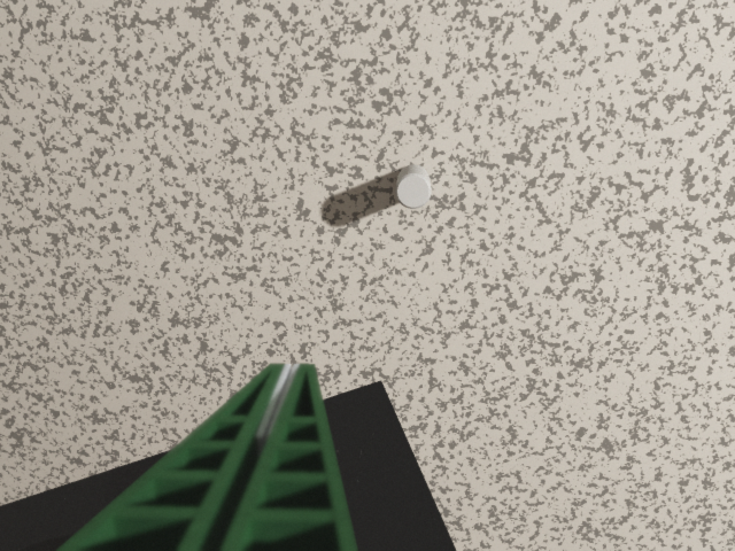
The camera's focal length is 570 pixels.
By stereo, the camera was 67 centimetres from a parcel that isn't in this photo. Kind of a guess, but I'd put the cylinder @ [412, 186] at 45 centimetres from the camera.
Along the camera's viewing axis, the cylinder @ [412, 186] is 33 centimetres out.
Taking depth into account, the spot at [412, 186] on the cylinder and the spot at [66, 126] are 24 centimetres apart.
